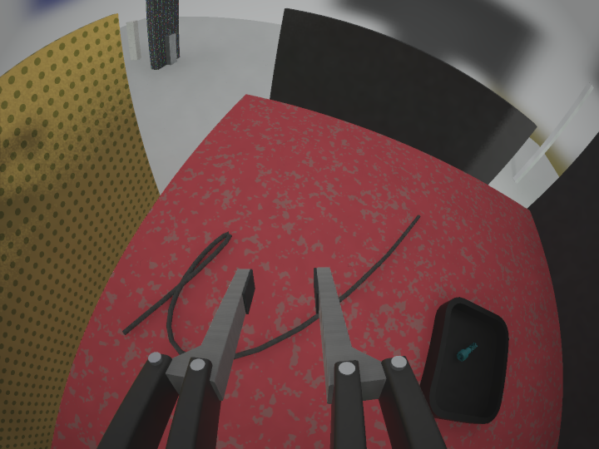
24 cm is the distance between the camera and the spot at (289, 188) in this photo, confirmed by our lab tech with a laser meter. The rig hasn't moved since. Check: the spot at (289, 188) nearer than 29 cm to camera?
Yep

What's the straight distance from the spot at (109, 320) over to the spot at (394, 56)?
~53.9 cm

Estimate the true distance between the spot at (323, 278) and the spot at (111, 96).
~48.6 cm

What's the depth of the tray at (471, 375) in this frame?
~16 cm

